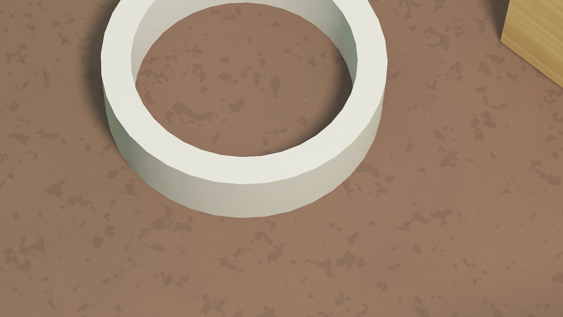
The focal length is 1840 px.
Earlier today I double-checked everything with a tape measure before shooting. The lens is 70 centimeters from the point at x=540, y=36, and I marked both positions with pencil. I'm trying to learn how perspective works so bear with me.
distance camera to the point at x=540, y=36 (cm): 70
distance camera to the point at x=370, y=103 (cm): 67.9
